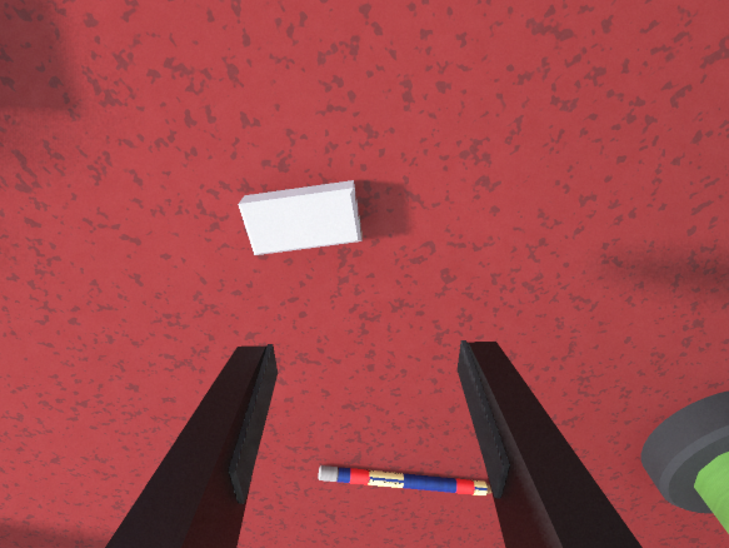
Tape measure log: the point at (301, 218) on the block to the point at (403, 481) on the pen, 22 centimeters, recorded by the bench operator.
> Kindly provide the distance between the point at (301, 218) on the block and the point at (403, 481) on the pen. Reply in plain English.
It comes to 22 centimeters.
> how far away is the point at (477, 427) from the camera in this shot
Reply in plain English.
The camera is 10.2 centimeters from the point at (477, 427).
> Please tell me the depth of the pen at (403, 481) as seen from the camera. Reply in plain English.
Depth: 29.1 centimeters.
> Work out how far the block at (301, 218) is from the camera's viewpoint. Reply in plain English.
17.4 centimeters from the camera.
